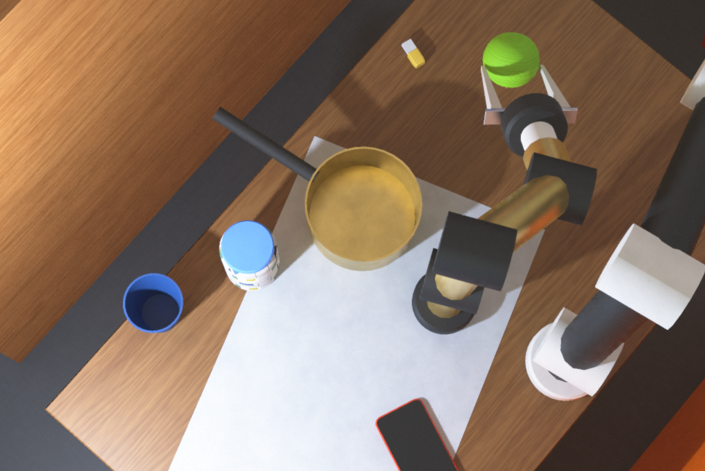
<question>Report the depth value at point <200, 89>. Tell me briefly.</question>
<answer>The distance between the lens and point <200, 89> is 2.63 m.</answer>
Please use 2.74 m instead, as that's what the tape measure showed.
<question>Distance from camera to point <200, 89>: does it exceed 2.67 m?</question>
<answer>Yes</answer>
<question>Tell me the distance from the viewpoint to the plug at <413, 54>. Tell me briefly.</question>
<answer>The camera sees the plug at <413, 54> at a depth of 2.41 m.</answer>
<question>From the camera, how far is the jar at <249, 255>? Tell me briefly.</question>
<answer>The depth of the jar at <249, 255> is 2.21 m.</answer>
